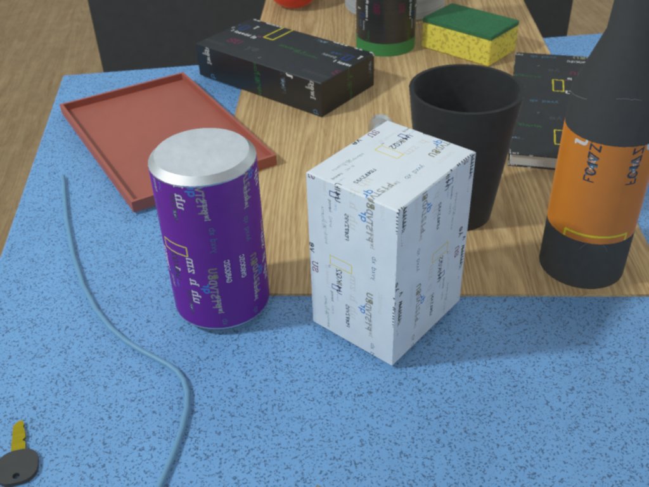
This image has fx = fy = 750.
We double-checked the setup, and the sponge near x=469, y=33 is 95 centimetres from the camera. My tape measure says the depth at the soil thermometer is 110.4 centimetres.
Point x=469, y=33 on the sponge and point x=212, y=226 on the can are 56.5 centimetres apart.
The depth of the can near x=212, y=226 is 52 centimetres.
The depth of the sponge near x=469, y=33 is 95 centimetres.
